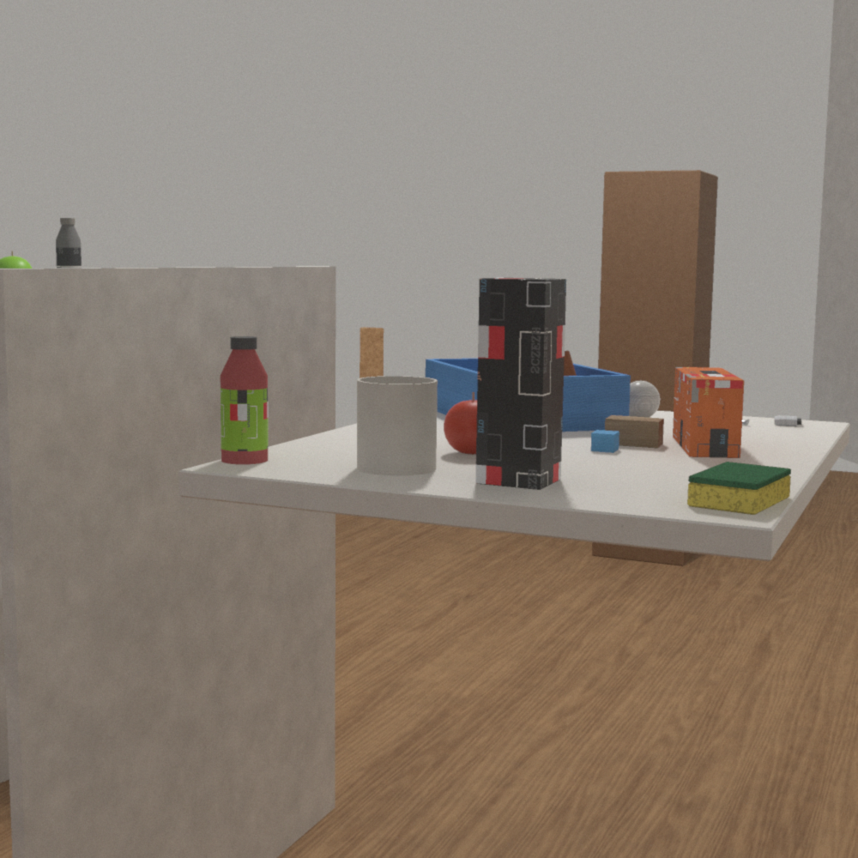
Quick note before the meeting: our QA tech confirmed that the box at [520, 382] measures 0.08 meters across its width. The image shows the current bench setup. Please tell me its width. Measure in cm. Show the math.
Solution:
Real size = 8.0 cm (given)
No estimate is needed, so the answer is 8.0 cm.
